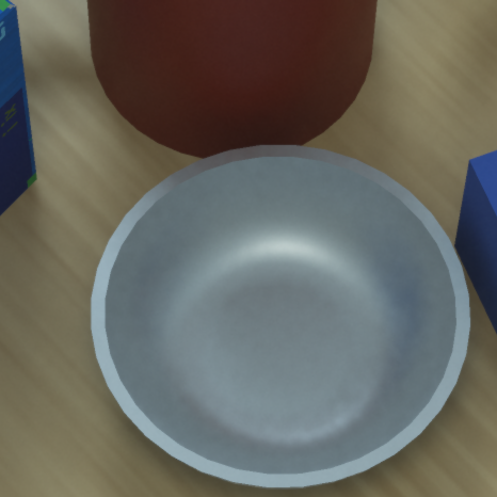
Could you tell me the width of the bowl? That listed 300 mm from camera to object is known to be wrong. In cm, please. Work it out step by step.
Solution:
Depth ≈ 60.3 cm
Endpoints: (91, 317), (469, 317)
Apparent span = 469 − 91 = 378 px
Focal length ≈ 2810 px
Physical span = depth × apparent span / focal length = 60.3 × 378 / 2810 = 8.1 cm
